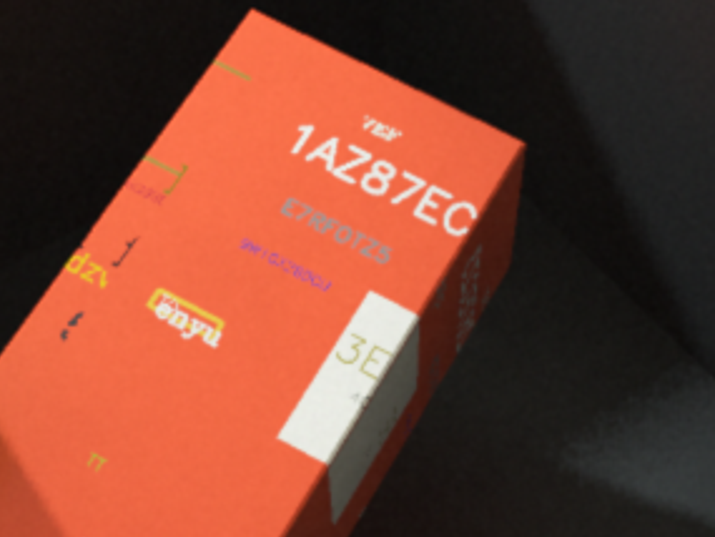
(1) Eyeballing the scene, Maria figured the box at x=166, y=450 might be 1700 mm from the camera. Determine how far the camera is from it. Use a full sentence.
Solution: The box at x=166, y=450 sits 387 mm from the camera.
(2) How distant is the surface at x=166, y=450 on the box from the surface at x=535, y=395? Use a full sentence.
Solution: A straight line from the surface at x=166, y=450 on the box to the surface at x=535, y=395 would be 162 mm long.
